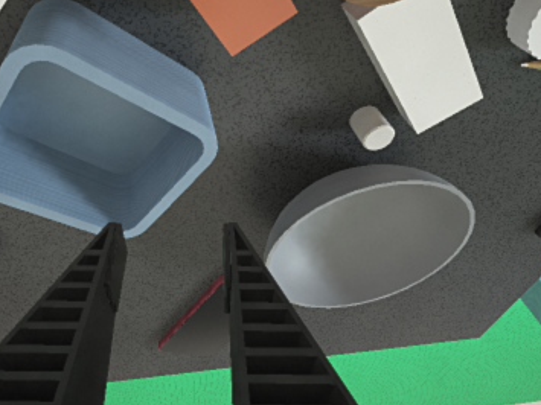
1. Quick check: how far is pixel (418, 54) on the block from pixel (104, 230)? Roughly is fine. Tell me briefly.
The straight-line distance between pixel (418, 54) on the block and pixel (104, 230) is 19 cm.
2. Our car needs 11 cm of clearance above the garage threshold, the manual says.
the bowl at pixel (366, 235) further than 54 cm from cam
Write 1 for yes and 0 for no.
0
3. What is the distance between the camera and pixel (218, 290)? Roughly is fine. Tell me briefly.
The z-distance from the camera to pixel (218, 290) is 39 cm.
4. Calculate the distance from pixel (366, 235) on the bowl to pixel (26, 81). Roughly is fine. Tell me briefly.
Straight-line distance, pixel (366, 235) on the bowl to pixel (26, 81): 29 cm.
